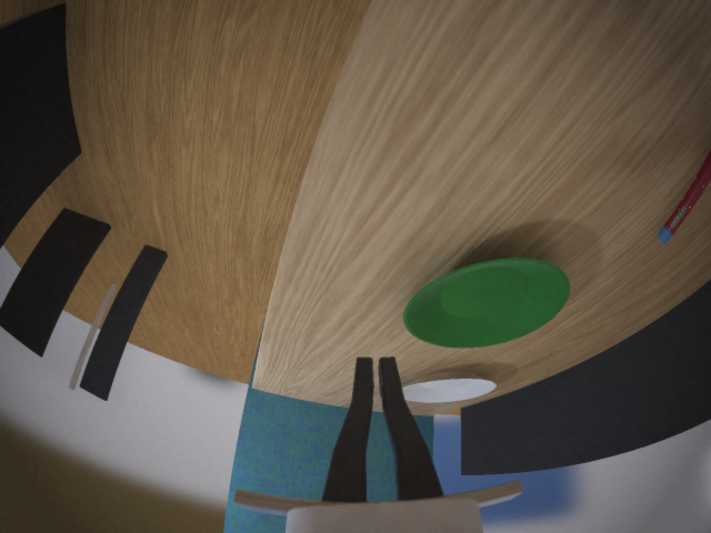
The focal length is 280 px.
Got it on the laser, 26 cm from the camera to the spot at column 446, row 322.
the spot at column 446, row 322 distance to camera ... 26 cm
